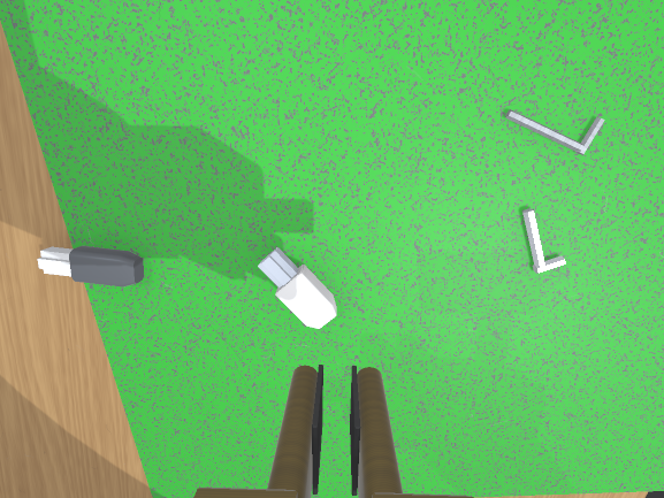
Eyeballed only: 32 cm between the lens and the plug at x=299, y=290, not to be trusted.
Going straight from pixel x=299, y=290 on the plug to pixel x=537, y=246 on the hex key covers 11.4 cm.
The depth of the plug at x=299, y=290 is 15.7 cm.
